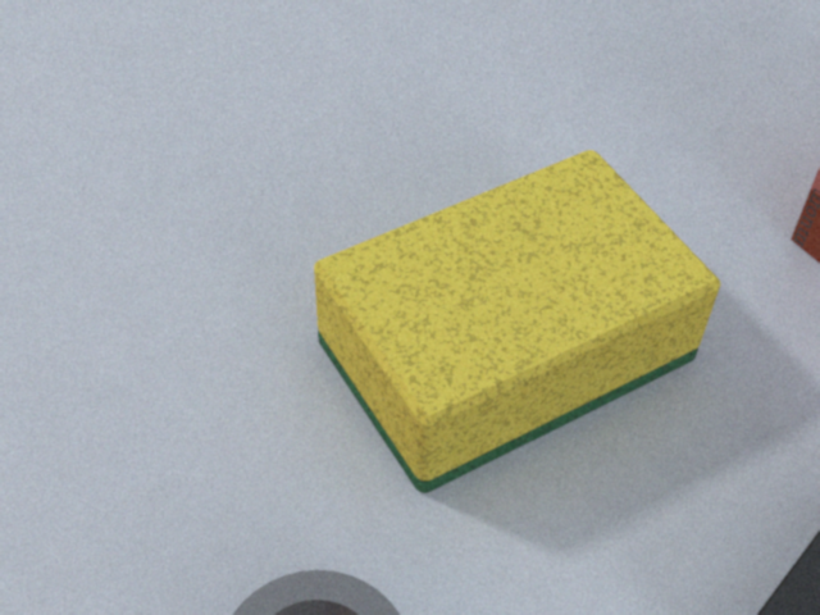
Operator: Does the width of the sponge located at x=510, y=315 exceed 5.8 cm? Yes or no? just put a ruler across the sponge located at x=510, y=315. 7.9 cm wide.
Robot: yes
